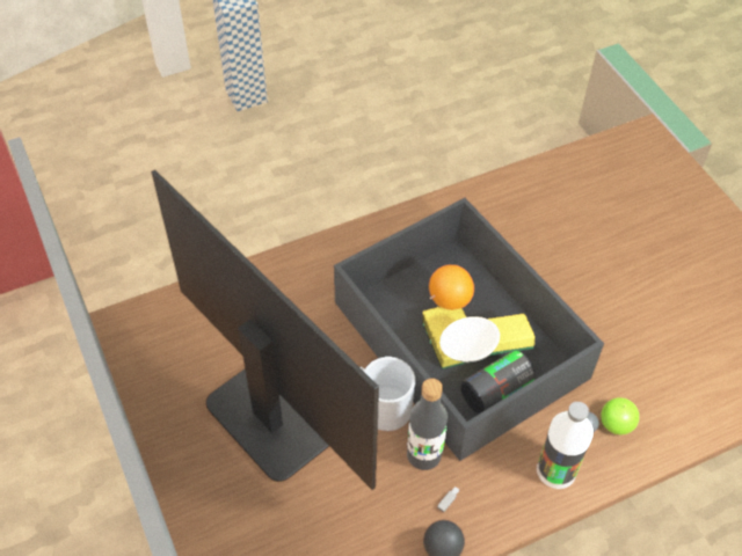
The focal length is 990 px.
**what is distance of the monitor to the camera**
around 1.54 meters

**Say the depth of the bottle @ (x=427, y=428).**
around 1.57 meters

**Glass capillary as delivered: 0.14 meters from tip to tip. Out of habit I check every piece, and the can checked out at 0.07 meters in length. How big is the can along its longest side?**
0.07 meters

